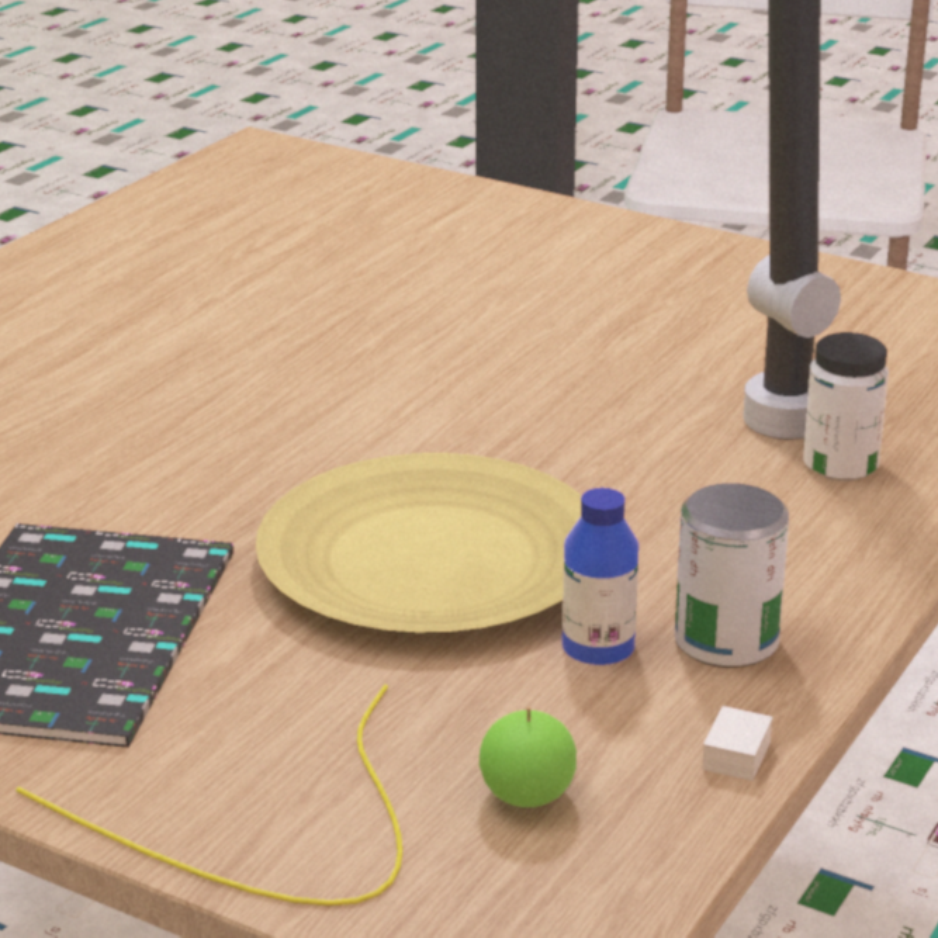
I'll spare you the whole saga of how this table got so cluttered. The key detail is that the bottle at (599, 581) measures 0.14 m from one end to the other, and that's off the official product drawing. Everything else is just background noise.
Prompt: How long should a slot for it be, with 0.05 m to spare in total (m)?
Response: 0.19 m

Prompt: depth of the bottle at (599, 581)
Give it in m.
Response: About 1.61 m

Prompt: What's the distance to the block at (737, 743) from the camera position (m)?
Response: About 1.52 m

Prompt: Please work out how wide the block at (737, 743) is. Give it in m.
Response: About 0.04 m

